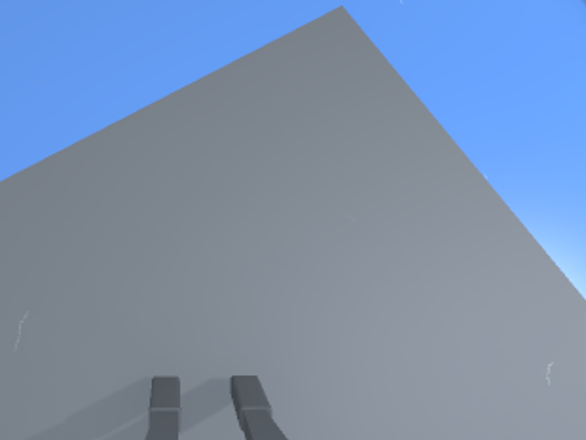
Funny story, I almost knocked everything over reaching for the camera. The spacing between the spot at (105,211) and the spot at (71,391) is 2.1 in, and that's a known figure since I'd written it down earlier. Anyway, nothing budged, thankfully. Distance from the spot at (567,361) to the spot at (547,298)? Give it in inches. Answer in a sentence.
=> It comes to 0.8 in.
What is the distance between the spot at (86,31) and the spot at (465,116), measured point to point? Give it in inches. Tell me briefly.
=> Straight line: 5.4 in.
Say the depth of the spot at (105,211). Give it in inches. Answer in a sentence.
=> The depth is 5.3 in.
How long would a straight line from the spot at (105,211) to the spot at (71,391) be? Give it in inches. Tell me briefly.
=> Straight line: 2.1 in.
